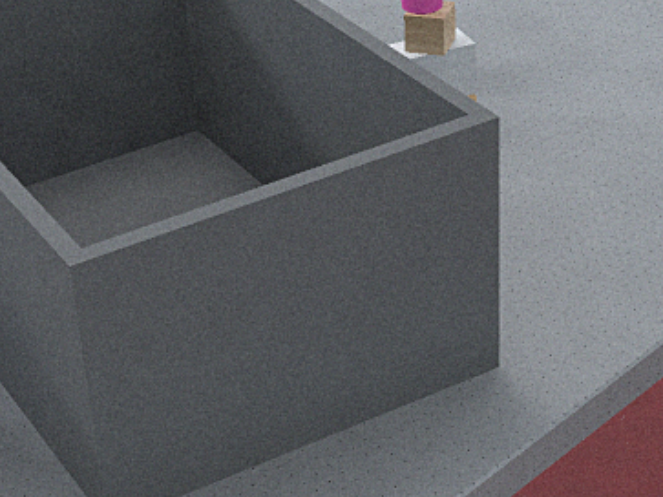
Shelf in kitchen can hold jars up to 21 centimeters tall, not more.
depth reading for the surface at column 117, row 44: 127 centimeters
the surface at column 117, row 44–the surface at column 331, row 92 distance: 22 centimeters
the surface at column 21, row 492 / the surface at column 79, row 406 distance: 8 centimeters
